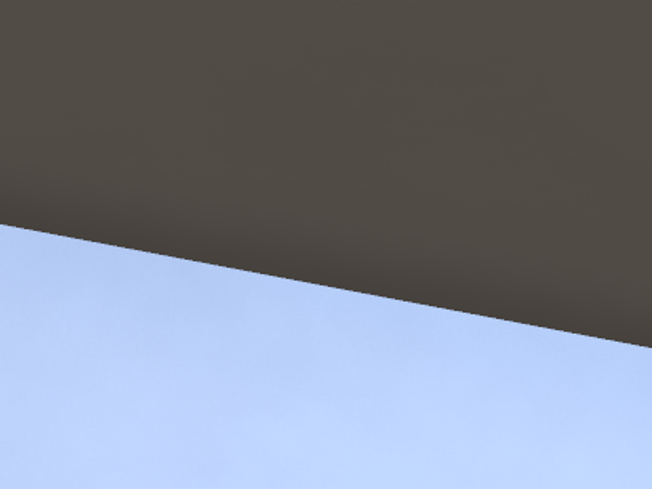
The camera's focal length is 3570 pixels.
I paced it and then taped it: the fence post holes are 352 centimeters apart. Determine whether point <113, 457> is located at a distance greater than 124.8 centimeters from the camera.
No.
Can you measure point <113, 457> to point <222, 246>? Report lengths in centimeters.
5.8 centimeters.
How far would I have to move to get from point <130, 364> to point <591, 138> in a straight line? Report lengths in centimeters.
13.1 centimeters.
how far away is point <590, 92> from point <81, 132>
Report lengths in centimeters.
11.8 centimeters.
